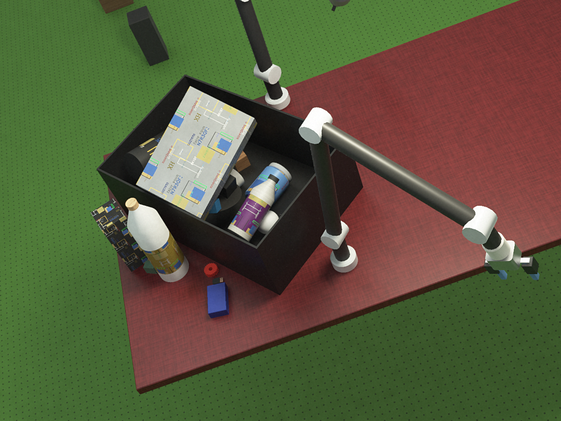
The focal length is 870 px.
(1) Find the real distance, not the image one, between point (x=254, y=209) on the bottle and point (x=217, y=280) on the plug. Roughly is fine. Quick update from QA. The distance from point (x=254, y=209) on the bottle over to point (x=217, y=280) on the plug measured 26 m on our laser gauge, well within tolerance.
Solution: 26 m can't be right. It looks like about 0.2 m.
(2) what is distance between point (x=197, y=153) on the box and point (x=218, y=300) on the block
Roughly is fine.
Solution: roughly 0.4 m
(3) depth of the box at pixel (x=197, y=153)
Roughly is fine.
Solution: roughly 2.3 m
